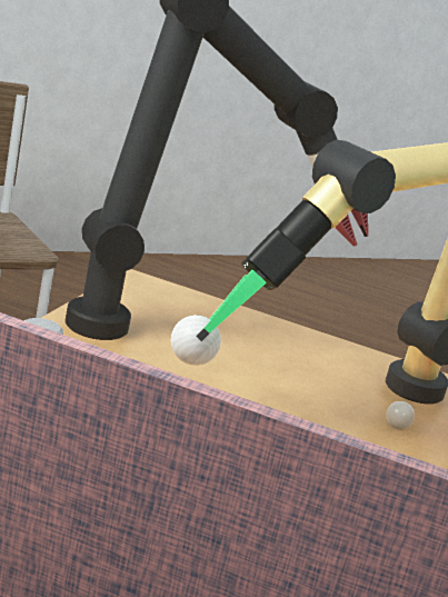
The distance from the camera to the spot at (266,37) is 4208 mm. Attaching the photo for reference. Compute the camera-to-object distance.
4208 mm.
